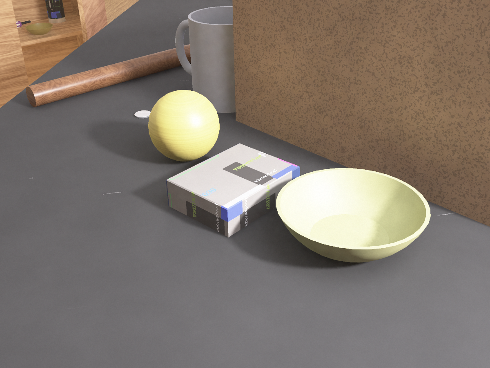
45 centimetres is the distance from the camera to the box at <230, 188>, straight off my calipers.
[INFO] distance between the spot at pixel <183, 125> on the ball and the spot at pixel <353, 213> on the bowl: 16 centimetres
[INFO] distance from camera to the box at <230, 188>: 45 centimetres
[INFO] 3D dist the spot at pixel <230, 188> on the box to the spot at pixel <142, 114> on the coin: 22 centimetres
